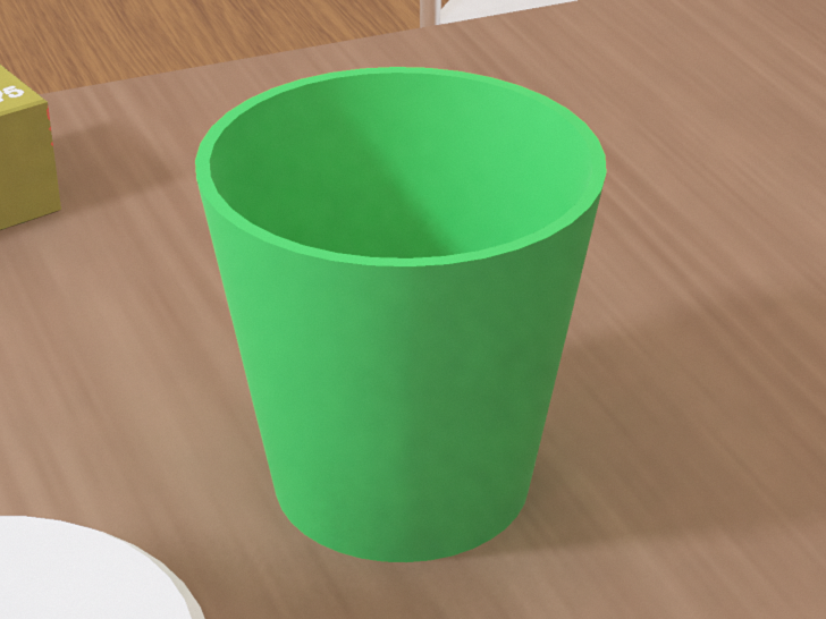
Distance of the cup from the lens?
38 cm
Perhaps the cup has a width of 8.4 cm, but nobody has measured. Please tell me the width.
7.6 cm
